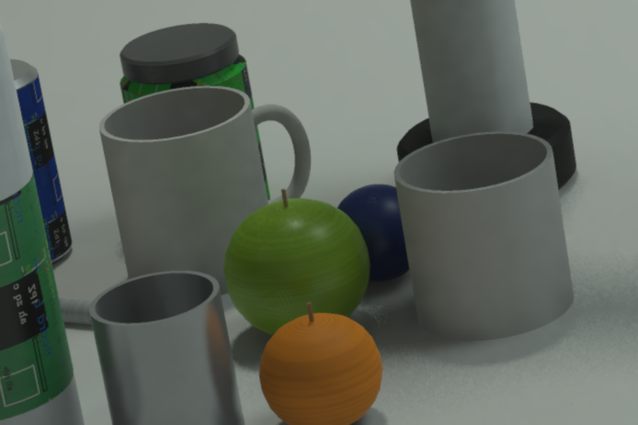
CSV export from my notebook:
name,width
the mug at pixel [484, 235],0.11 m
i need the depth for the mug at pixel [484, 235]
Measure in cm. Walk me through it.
Real span ≈ 11.0 cm (as stated)
Endpoints: (406, 248), (562, 224)
Span in pixels = √((562 - 406)² + (248 - 224)²) = 158 px
Focal length ≈ 3030 px
Distance = focal length × real span / span in pixels = 3030 × 11.0 / 158 = 210.9 cm
